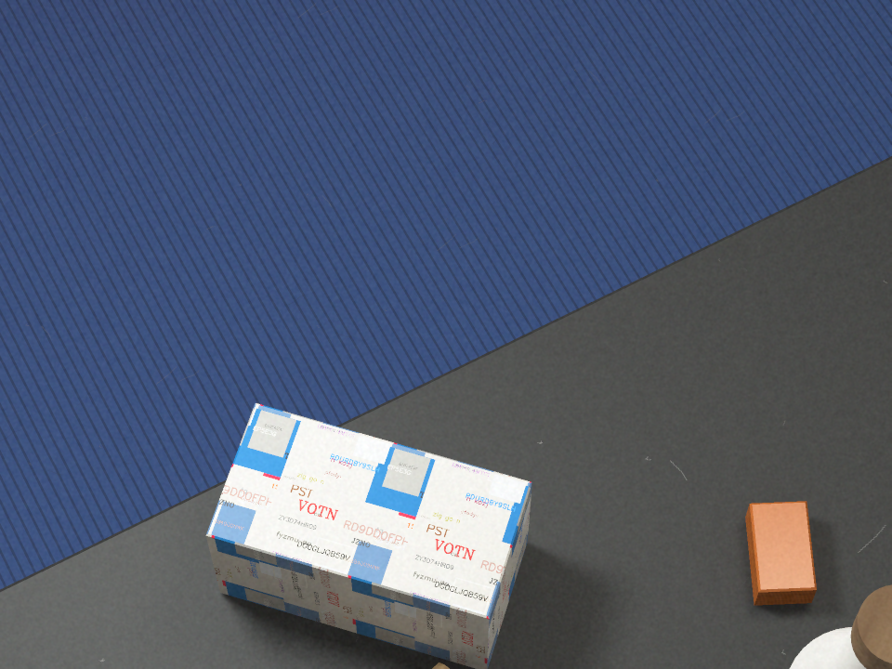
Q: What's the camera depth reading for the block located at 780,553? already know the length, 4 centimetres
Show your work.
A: Real size ≈ 4.0 cm (as stated)
Endpoints: (775, 503), (785, 603)
Size in pixels = √((785 - 775)² + (603 - 503)²) = 100 px
Focal length ≈ 2500 px
Depth = focal length · real size / size in pixels = 2500 · 4.0 / 100 = 100.0 cm
